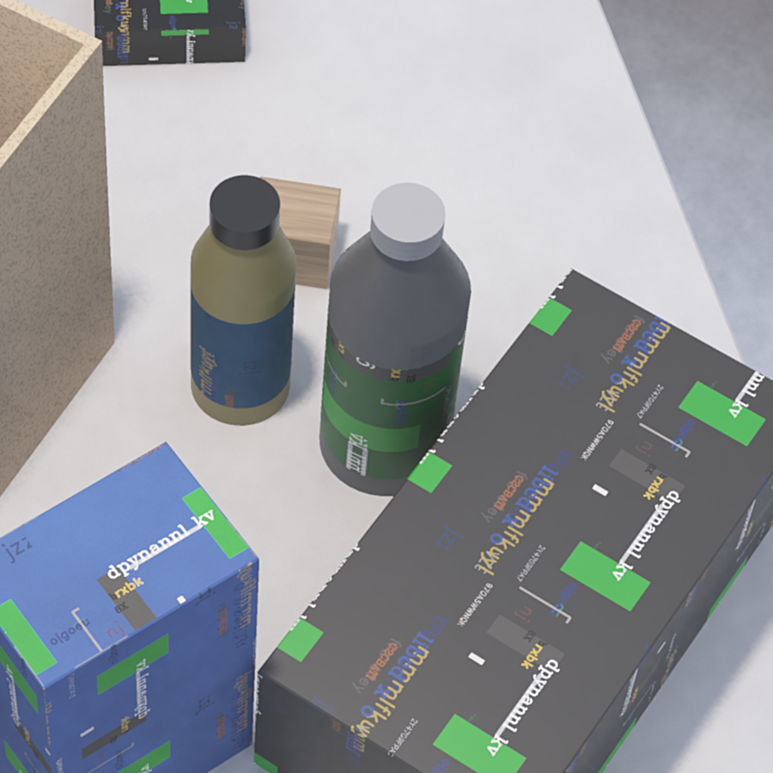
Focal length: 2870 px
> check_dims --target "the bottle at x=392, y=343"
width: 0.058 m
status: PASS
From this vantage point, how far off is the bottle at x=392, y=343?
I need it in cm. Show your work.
Real size = 5.8 cm (given)
Opposite edges: (327, 330), (463, 348)
Size in pixels = √((463 - 327)² + (348 - 330)²) = 137 px
Distance from the camera = focal length · real size / size in pixels = 2870 · 5.8 / 137 = 121.5 cm
